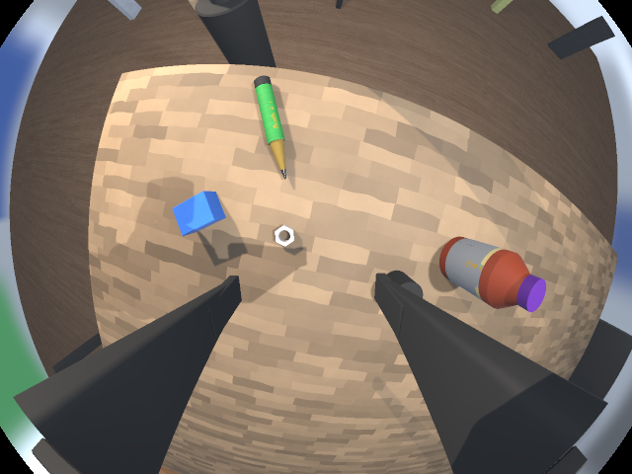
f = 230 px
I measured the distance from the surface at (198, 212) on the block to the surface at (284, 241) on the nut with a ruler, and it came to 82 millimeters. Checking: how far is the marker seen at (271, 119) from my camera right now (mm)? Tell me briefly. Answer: That's 181 millimeters.
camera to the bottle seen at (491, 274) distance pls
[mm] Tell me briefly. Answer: The camera is 139 millimeters from the bottle seen at (491, 274).
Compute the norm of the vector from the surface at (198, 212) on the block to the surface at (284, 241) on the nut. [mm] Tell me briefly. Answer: 82 millimeters, as you mentioned.
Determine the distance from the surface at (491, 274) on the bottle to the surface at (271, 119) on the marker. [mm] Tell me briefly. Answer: 222 millimeters
